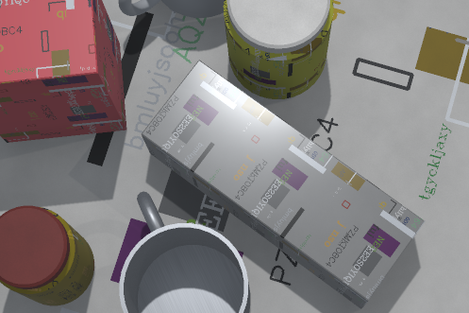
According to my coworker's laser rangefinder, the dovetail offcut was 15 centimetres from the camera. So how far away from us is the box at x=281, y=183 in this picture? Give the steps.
Physical size ≈ 20.2 cm
Edges: (165, 102), (393, 265)
Size in the image = √((393 - 165)² + (265 - 102)²) = 280 px
Focal length ≈ 1190 px
Depth = focal length · physical size / size in the image = 1190 · 20.2 / 280 = 85.8 cm
